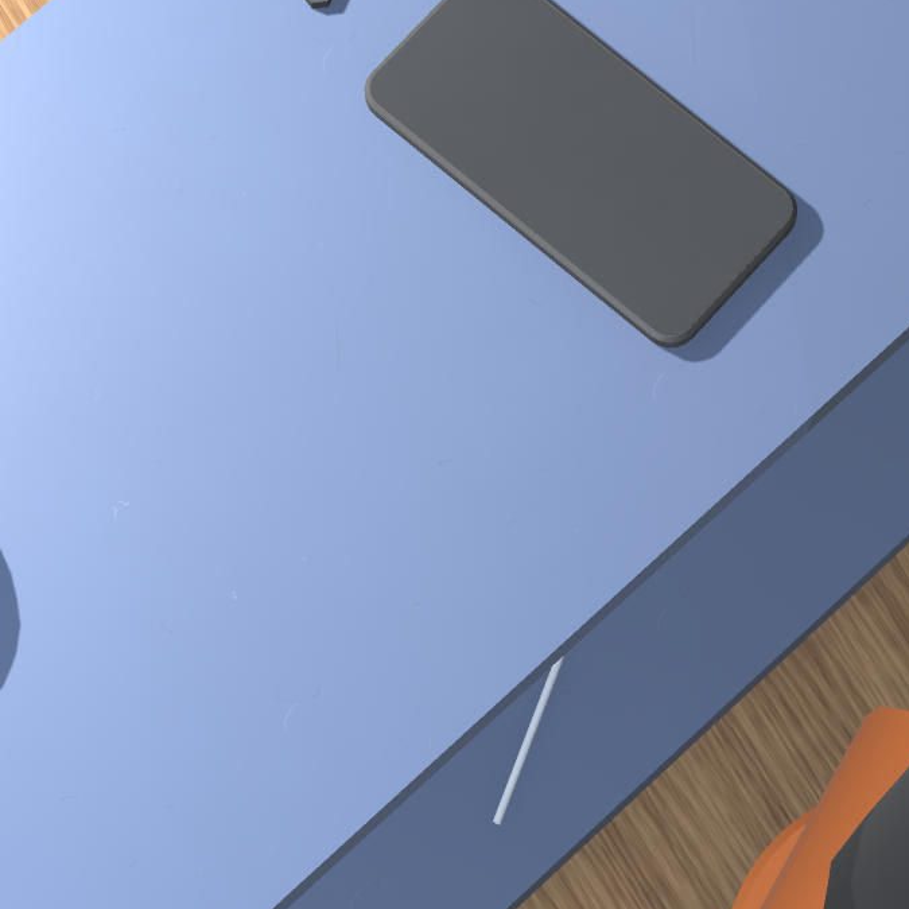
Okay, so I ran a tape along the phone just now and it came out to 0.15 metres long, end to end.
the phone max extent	0.15 metres
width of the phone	0.07 metres
